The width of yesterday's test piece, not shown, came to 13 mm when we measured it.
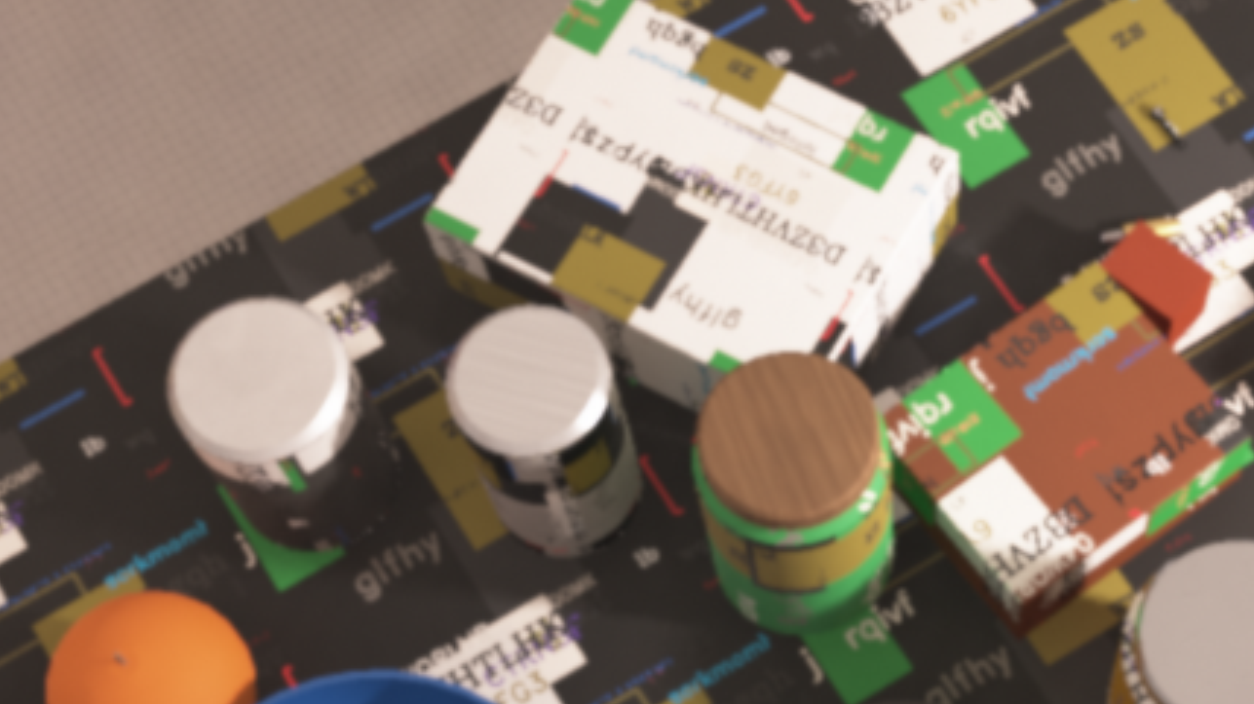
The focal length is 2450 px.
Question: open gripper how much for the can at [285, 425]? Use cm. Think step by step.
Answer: Distance from the camera ≈ 99.9 cm
Edges: (214, 473), (357, 377)
Span in pixels = sqrt((357 - 214)^2 + (473 - 377)^2) = 172 px
Actual span = distance from the camera * span in pixels / focal length = 99.9 * 172 / 2450 = 7.0 cm
